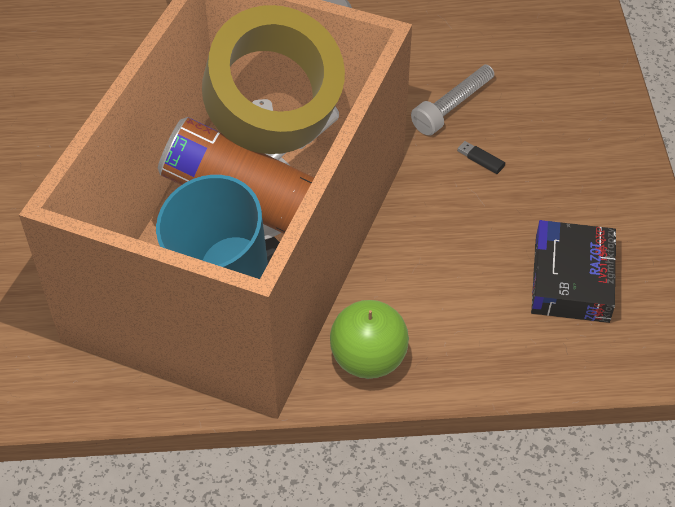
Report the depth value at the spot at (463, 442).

Around 1.854m.

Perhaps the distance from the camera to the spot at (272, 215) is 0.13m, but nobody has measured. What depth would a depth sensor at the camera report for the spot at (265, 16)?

Around 0.985m.

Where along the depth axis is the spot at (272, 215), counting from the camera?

Around 0.996m.

